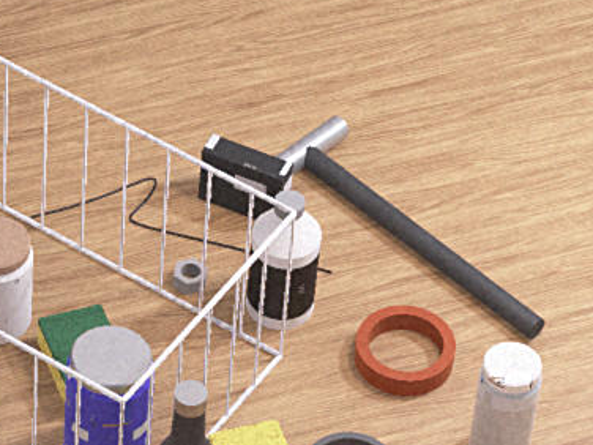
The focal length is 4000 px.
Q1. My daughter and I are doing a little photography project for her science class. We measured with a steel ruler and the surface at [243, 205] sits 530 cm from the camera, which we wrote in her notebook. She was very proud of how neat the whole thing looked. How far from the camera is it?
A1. 530 cm

